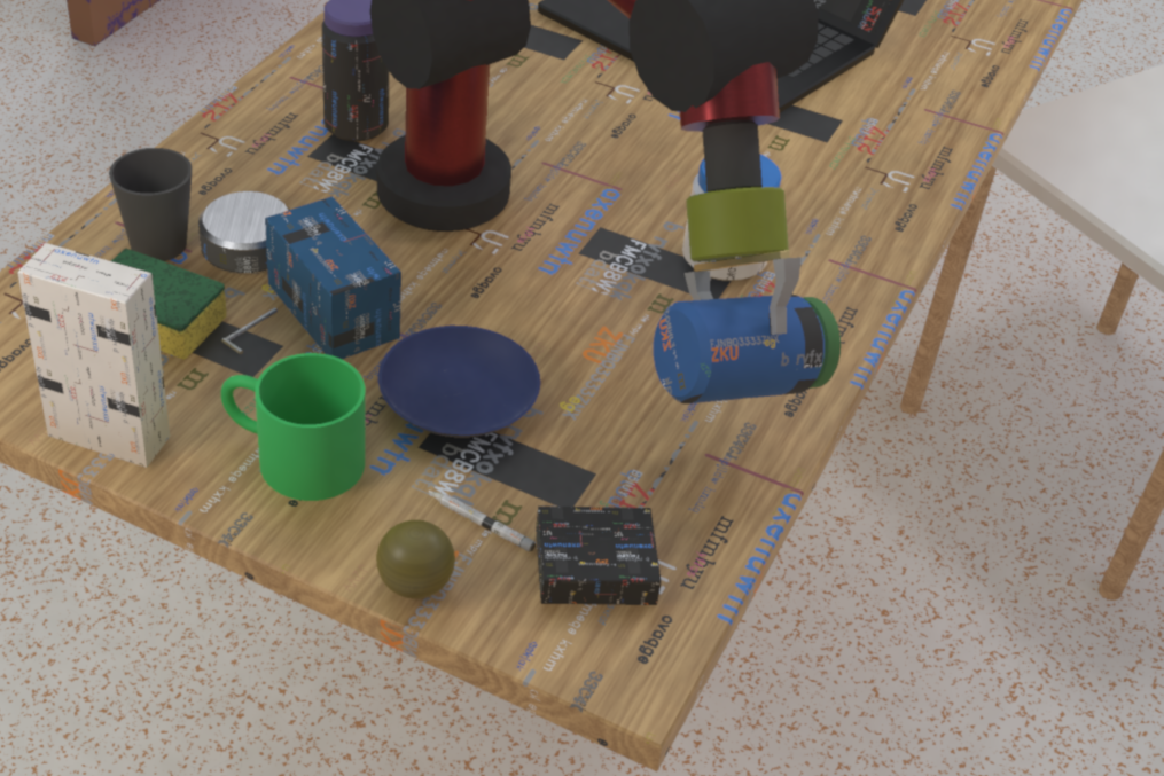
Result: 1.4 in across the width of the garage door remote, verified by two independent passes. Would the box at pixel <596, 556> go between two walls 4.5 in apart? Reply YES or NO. YES
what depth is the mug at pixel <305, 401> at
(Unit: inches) 50.7
